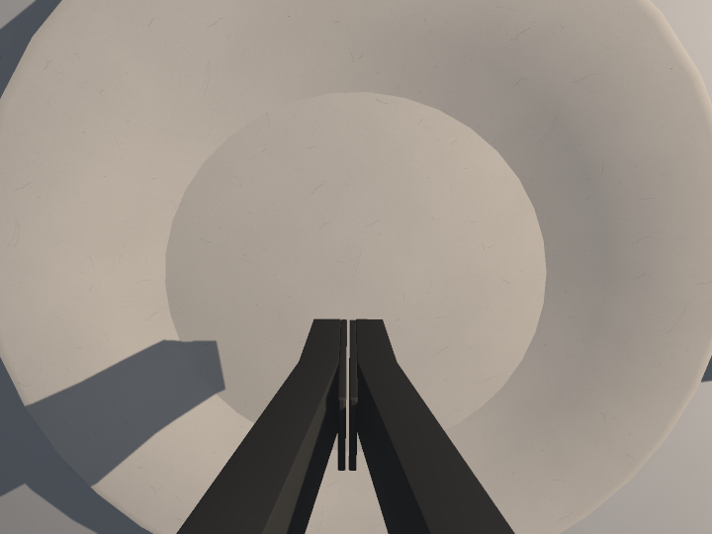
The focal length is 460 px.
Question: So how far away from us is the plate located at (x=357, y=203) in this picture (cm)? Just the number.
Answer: 15.8

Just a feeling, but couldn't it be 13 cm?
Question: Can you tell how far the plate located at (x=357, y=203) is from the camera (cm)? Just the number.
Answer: 15.8

